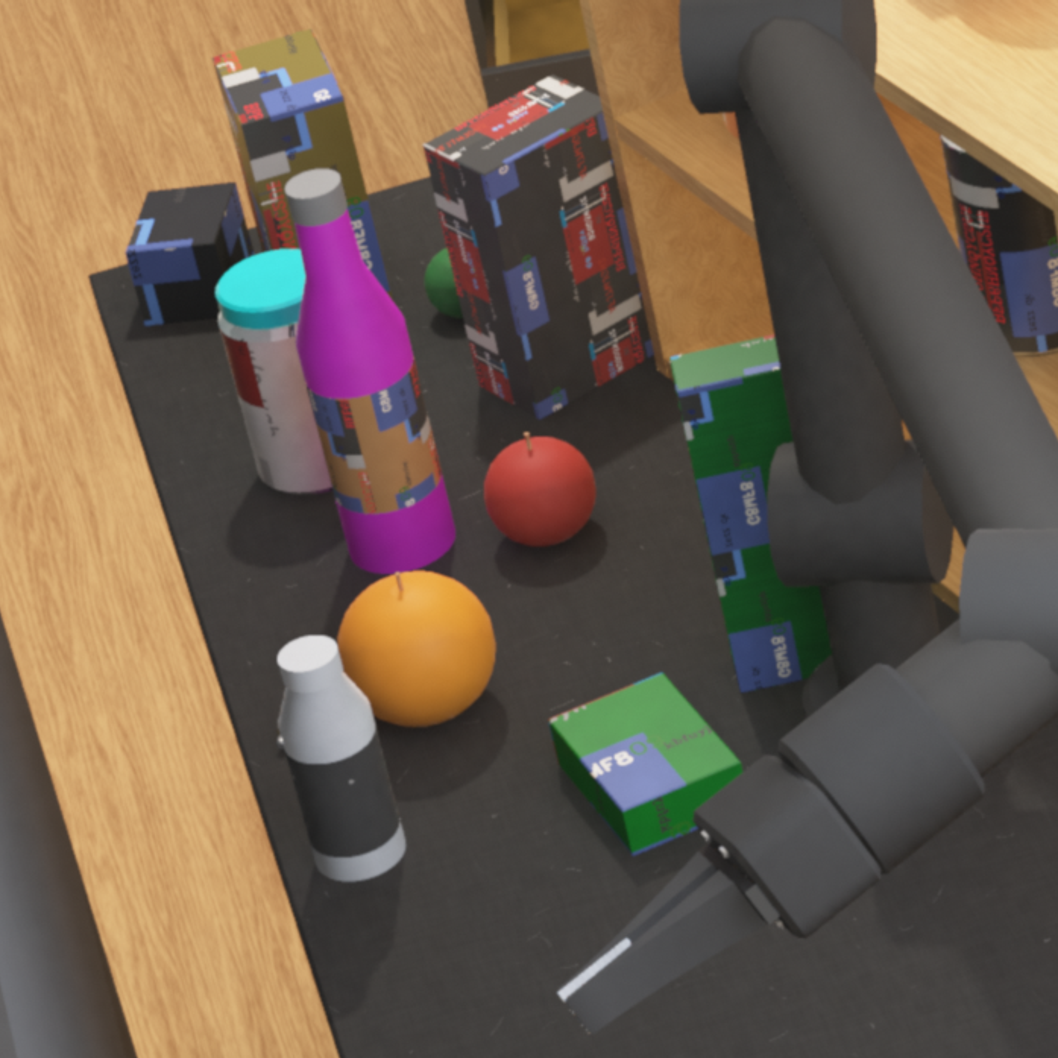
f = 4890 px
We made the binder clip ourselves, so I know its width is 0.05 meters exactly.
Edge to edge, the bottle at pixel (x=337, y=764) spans 0.05 meters.
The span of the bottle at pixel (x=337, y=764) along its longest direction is 0.13 meters.
